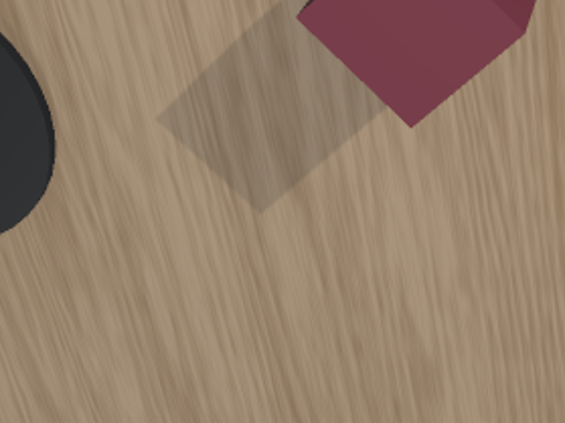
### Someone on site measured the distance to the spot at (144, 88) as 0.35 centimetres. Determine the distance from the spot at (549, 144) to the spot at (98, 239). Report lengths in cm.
About 15.5 centimetres.

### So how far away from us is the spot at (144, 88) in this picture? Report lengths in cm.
About 37.5 centimetres, going by the photo. Is 0.35 centimetres a typo?

